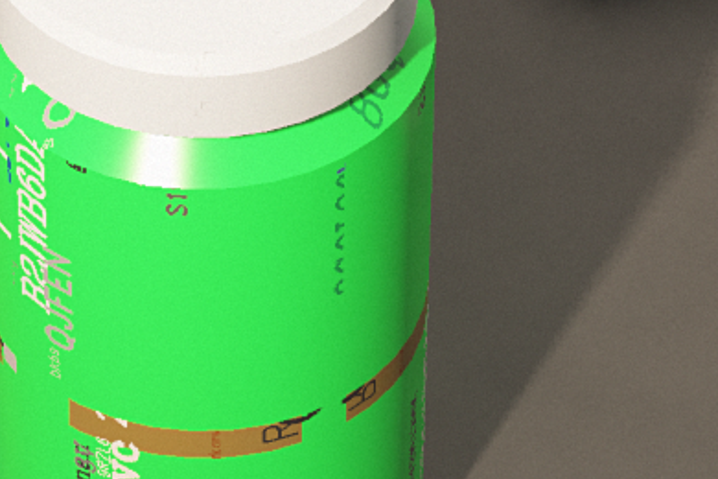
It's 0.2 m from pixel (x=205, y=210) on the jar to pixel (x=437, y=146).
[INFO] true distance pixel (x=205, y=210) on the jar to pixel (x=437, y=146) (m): 0.2
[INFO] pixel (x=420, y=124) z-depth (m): 1.027
